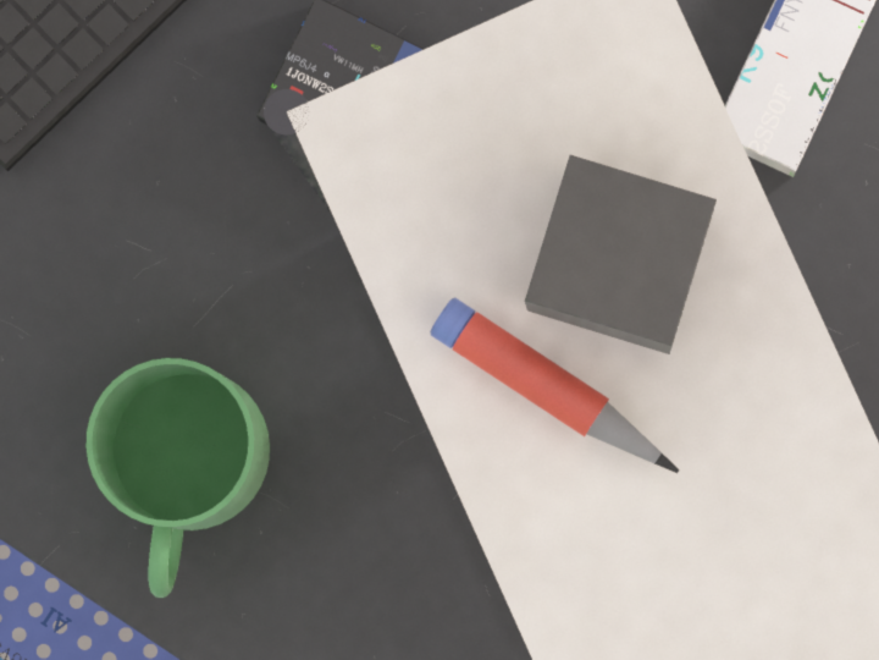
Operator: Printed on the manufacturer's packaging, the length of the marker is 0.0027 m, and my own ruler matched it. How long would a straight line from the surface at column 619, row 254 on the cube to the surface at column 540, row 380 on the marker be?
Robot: 0.07 m
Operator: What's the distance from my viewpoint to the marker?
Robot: 1.74 m
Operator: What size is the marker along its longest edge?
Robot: 0.0027 m can't be right. It looks like about 0.11 m.
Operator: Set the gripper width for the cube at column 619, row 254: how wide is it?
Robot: 0.06 m
